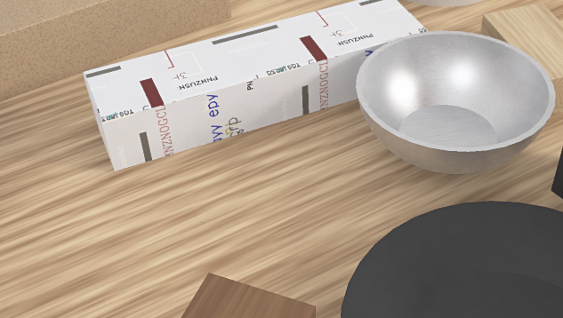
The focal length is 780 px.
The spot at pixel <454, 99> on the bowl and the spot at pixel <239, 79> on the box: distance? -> 12.3 cm.
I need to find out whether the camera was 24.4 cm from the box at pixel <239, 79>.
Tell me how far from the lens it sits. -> 41.2 cm.
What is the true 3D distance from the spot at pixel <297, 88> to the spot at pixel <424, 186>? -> 8.9 cm.
